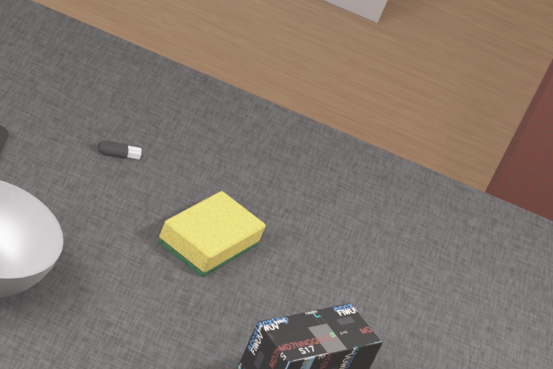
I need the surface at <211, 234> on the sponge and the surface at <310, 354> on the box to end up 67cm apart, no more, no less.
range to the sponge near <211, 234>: 196cm.
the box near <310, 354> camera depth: 181cm.
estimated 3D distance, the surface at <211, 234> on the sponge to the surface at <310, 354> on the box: 22cm.
